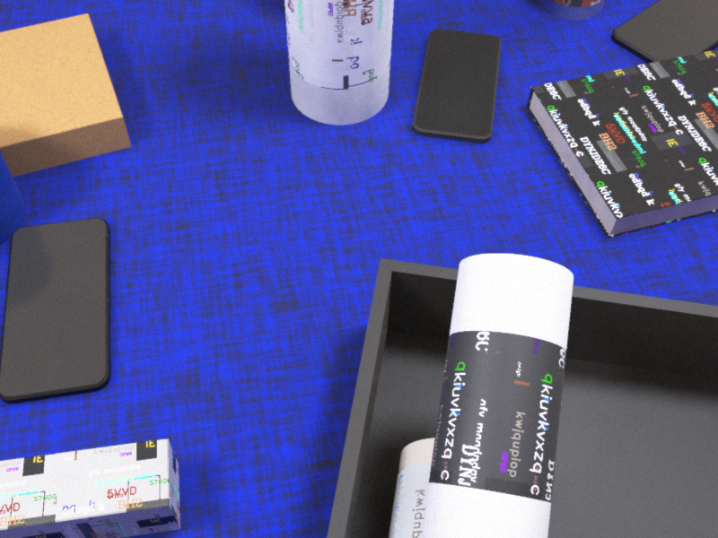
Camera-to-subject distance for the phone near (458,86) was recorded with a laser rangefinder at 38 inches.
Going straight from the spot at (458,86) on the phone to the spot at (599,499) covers 20 inches.
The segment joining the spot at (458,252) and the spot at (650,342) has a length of 8.3 inches.
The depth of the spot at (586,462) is 27.2 inches.
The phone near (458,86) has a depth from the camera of 38 inches.
